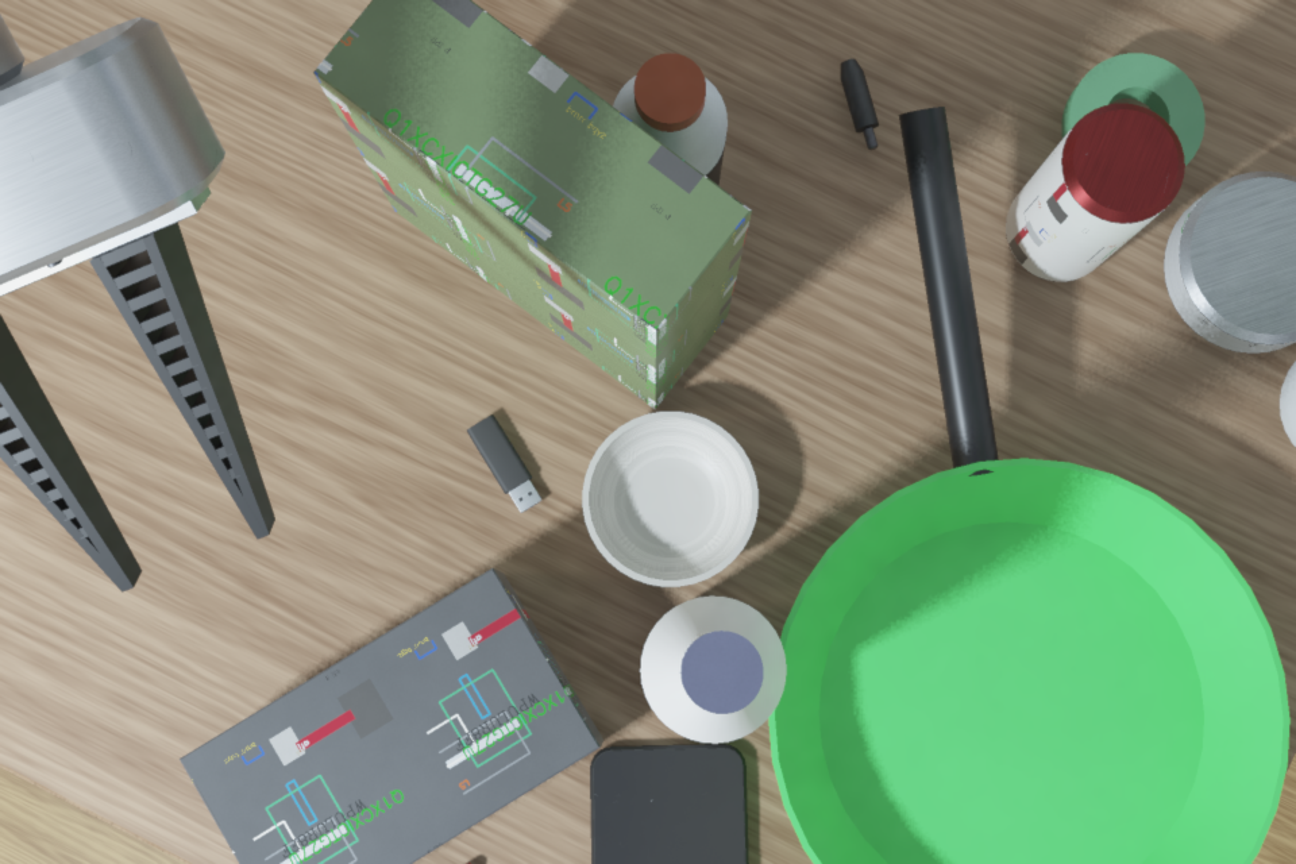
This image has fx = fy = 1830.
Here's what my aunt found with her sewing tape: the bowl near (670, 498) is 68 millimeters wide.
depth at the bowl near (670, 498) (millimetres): 730
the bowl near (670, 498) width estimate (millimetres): 68
